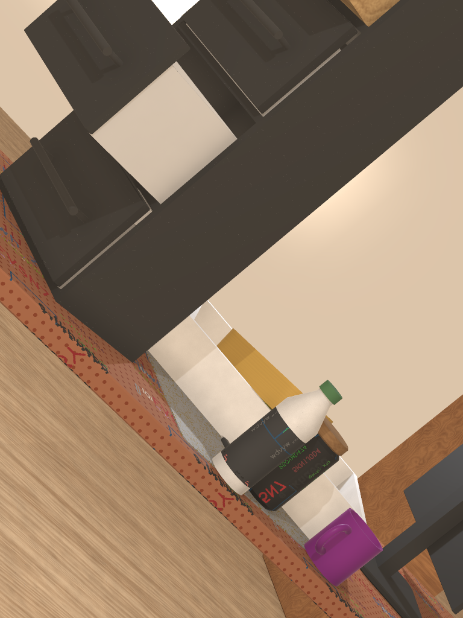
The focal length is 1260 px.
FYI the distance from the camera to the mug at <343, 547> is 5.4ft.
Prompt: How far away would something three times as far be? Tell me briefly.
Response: It works out to 16.2ft.

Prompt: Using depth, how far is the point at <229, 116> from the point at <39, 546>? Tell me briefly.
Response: Taking depth into account, the point at <229, 116> and the point at <39, 546> are 4.1ft apart.

